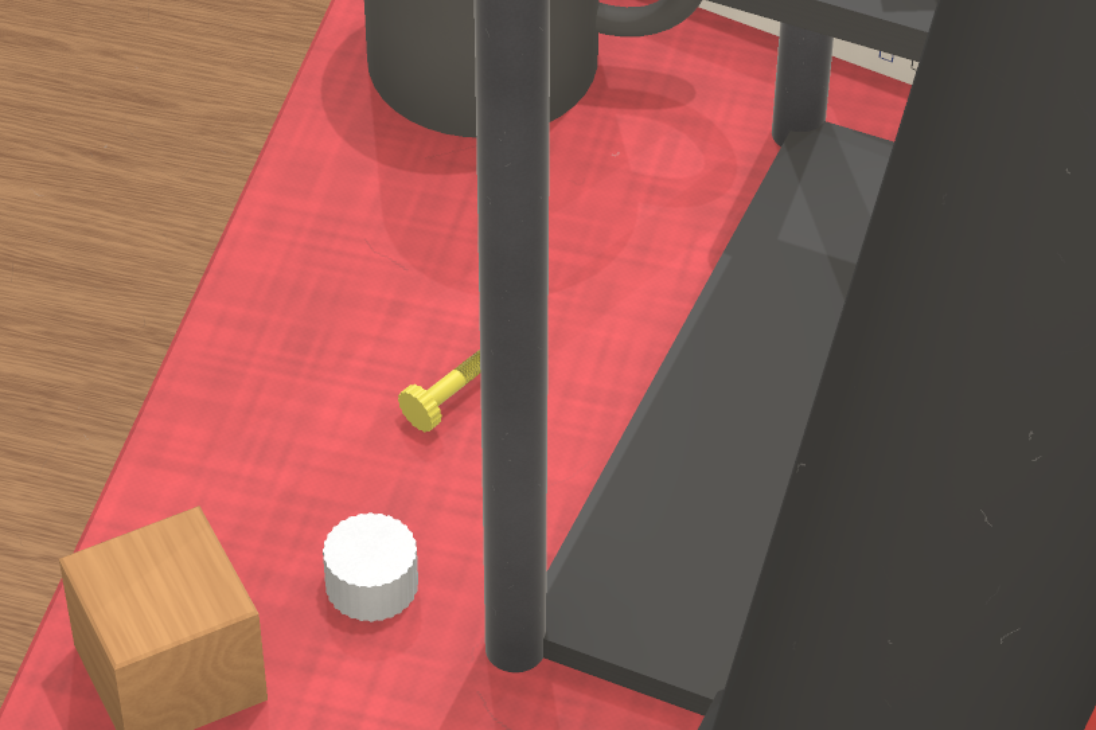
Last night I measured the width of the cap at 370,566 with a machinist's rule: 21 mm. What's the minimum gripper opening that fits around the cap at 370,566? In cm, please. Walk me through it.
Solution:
Physical size ≈ 2.1 cm (as stated)
Answer: 2.1 cm
